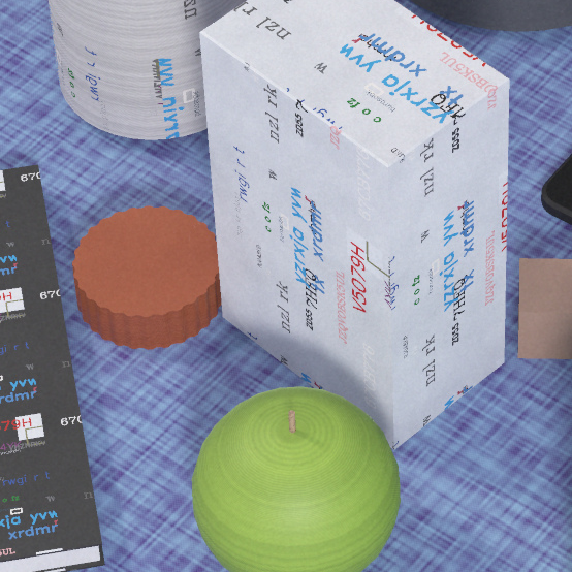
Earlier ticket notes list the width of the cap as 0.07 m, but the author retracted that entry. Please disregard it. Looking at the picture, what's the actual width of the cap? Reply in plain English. It's about 0.06 m across.
